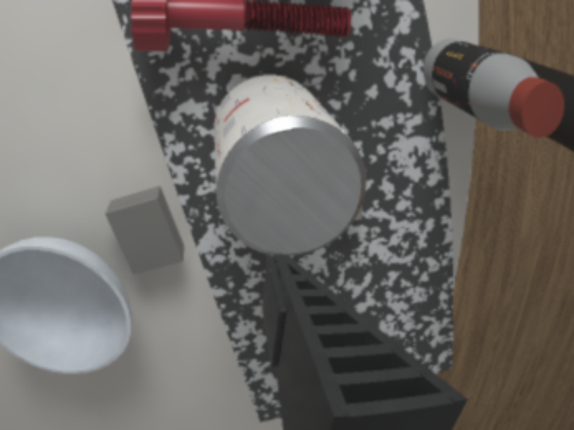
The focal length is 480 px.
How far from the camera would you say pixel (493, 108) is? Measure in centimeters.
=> ~24.9 cm
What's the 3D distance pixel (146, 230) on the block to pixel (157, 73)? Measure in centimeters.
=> ~10.9 cm
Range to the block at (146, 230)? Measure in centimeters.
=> ~32.4 cm
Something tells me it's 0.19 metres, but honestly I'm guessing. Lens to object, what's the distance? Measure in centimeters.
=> ~32.4 cm
